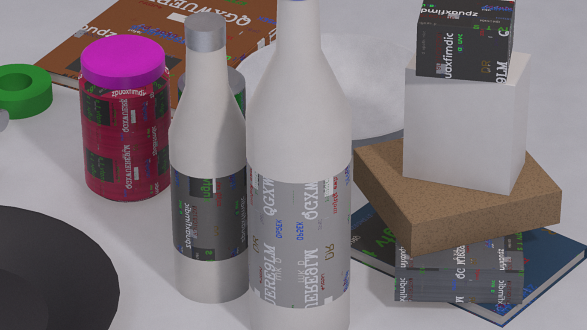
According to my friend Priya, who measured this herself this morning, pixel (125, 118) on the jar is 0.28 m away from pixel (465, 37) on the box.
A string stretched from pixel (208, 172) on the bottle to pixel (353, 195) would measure 0.2 m.
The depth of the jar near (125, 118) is 1.58 m.
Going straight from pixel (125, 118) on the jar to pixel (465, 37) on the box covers 0.28 m.
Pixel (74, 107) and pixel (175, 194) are 0.29 m apart.
